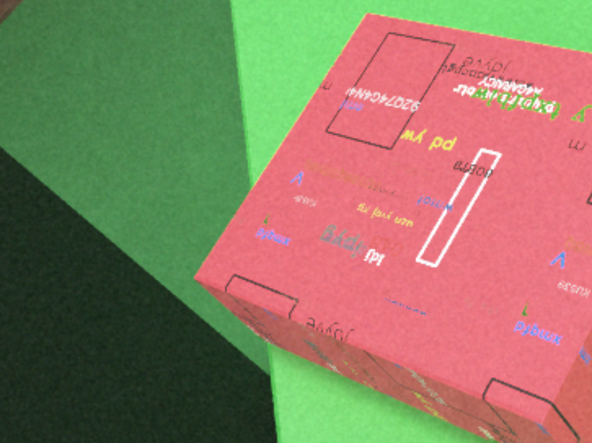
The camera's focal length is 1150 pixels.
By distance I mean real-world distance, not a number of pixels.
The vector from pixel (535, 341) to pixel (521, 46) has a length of 7.4cm.
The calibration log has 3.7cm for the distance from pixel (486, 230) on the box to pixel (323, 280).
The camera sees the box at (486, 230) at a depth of 23cm.
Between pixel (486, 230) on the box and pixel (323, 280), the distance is 3.7cm.
